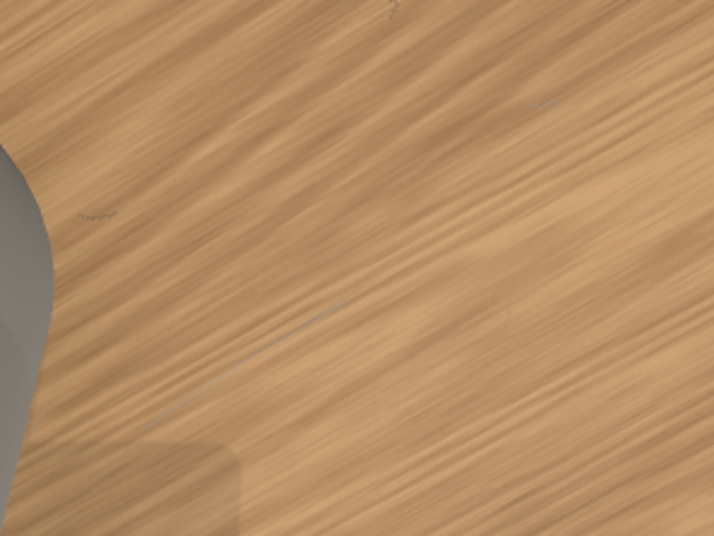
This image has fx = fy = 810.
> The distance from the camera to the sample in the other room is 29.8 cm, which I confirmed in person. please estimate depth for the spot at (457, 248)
around 13.9 cm
